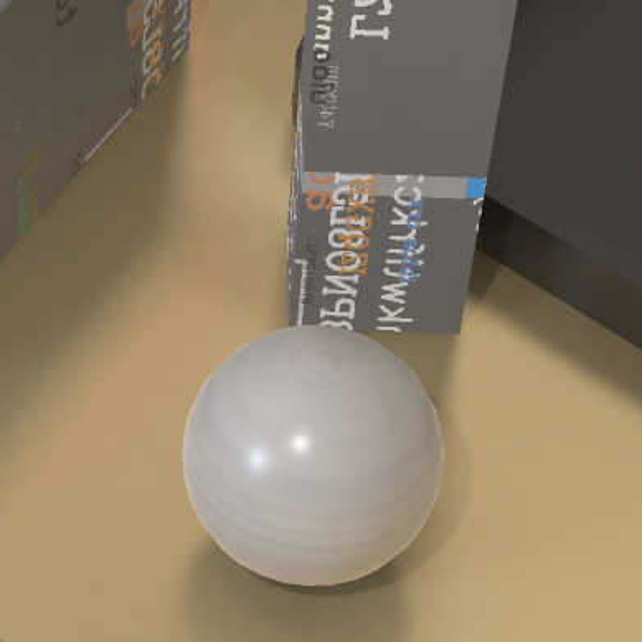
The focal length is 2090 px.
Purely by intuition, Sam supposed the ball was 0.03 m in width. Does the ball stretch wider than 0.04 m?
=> Yes.
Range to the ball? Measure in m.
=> 0.43 m.
